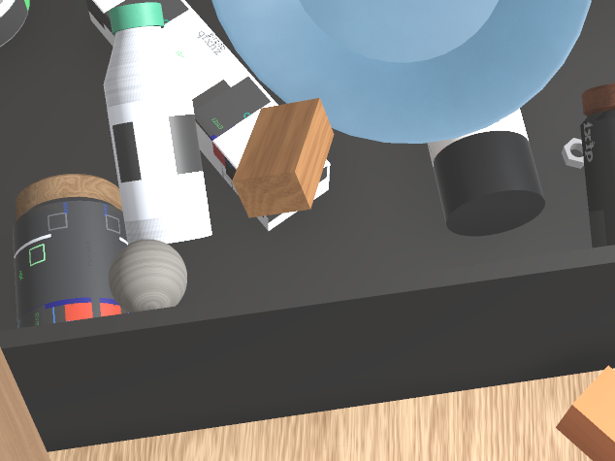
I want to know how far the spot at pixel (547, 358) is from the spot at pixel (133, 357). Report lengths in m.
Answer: 0.24 meters
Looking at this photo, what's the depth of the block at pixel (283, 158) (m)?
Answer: 0.6 meters
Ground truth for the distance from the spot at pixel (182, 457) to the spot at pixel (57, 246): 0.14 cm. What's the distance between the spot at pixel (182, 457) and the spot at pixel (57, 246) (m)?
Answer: Roughly 0.14 meters. The 0.14 cm figure must have the wrong number or unit.
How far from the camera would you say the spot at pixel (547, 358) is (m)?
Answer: 0.66 meters
